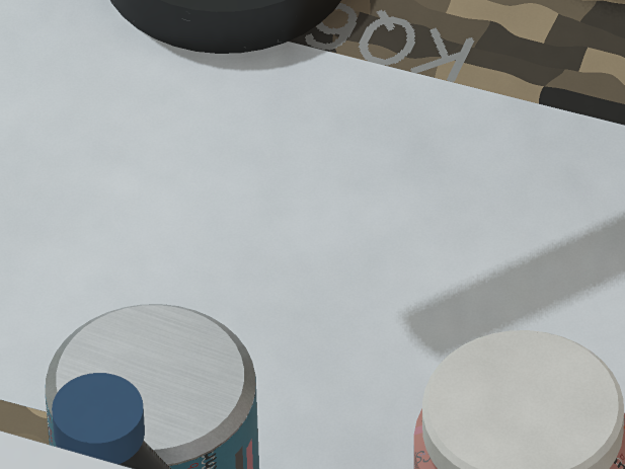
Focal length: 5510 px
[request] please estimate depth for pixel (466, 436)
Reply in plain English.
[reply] I'd say 1.88 m.
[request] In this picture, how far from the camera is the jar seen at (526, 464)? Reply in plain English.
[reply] Estimated at 1.87 m.
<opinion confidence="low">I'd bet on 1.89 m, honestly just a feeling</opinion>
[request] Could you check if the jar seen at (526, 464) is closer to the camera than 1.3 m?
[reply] nope
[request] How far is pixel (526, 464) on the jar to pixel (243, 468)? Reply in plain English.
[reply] About 0.12 m.
